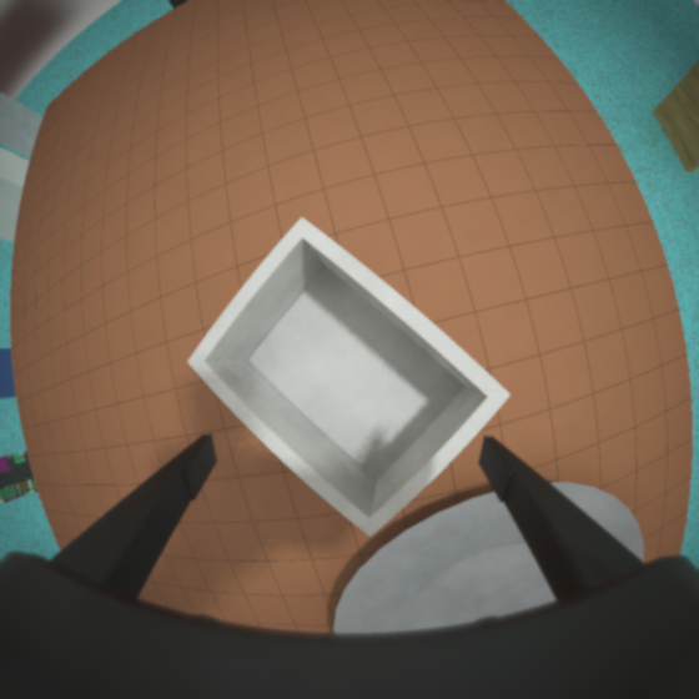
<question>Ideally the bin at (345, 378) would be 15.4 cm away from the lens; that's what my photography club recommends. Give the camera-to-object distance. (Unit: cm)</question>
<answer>20.4</answer>
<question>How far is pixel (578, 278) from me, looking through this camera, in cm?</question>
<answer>18.4</answer>
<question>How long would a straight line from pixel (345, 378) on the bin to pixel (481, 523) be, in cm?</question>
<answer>12.9</answer>
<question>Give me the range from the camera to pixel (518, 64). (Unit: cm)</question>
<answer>18.9</answer>
